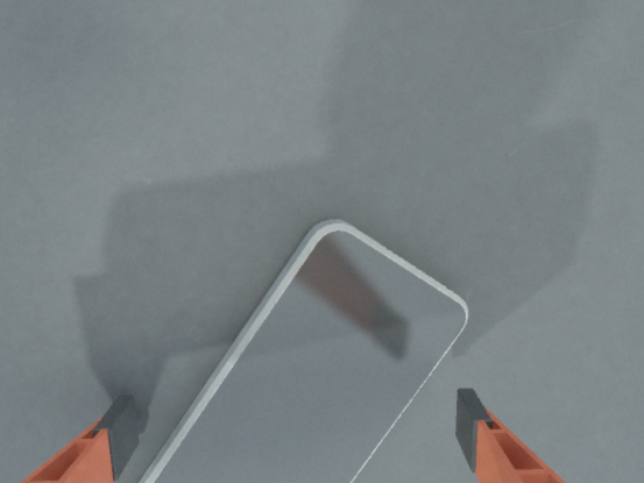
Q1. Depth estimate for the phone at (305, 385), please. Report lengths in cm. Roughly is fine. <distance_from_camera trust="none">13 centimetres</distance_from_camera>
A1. 18

